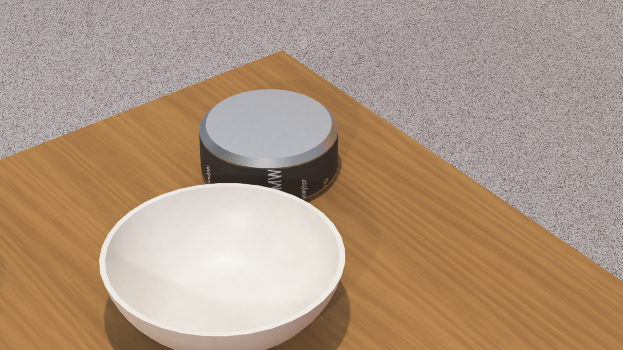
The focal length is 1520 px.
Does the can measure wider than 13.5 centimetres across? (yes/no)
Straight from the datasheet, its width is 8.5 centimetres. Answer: no
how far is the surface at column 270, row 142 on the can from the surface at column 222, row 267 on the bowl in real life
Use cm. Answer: 9.1 centimetres
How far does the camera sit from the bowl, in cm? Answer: 86.1 centimetres
